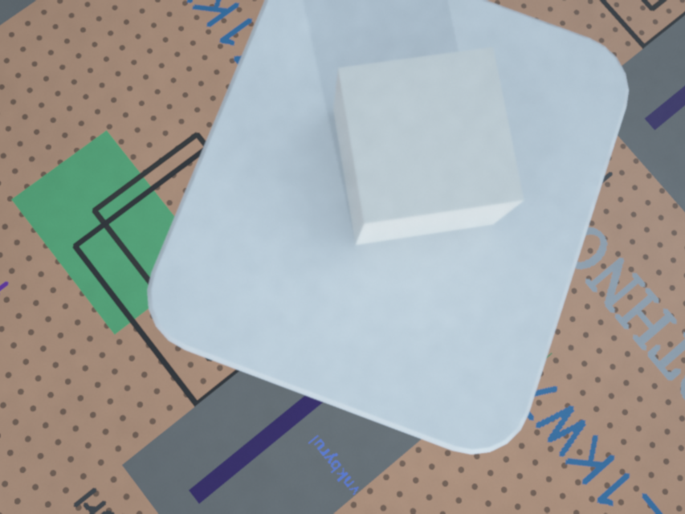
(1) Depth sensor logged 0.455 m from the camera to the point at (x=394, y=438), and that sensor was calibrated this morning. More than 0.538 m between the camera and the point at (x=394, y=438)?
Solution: no
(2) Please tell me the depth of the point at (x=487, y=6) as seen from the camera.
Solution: around 0.218 m
